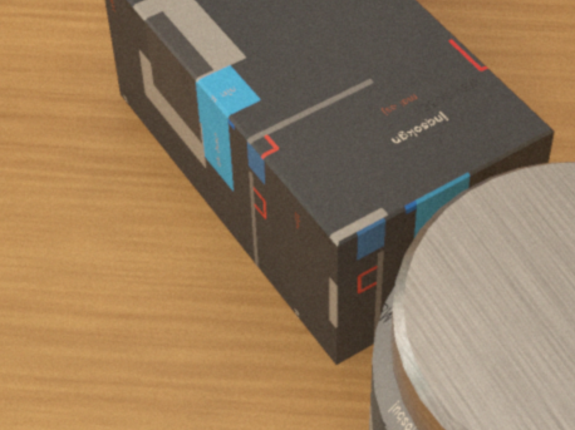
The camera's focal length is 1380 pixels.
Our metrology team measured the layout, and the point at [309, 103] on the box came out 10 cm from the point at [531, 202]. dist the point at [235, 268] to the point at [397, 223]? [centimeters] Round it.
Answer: 6
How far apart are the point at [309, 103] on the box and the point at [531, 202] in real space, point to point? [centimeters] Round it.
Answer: 10
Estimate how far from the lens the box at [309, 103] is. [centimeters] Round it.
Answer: 32
